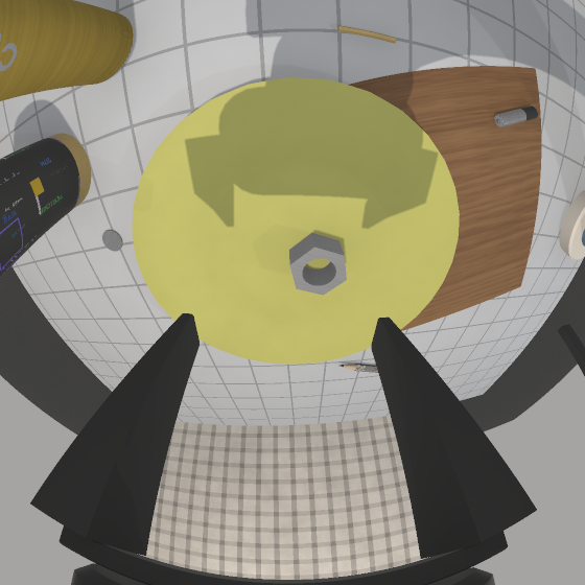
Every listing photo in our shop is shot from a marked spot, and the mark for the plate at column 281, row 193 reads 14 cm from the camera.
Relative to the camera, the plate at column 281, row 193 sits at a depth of 14 cm.
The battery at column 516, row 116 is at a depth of 9.2 cm.
